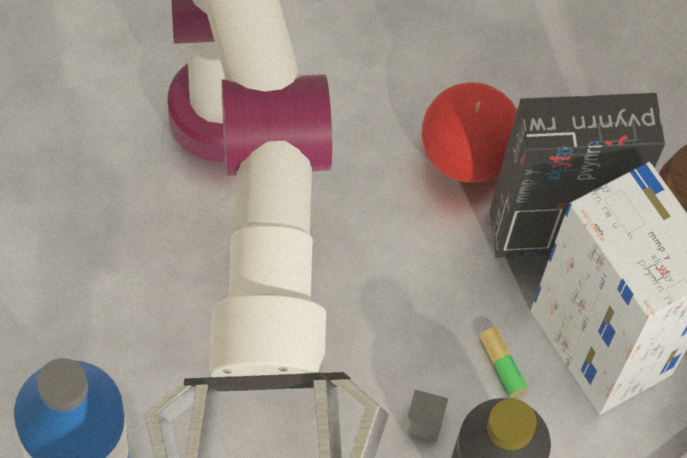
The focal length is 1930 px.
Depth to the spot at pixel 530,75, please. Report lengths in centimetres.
The spot at pixel 530,75 sits about 148cm away.

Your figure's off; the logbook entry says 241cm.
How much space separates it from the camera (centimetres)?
According to the information above, 241cm.

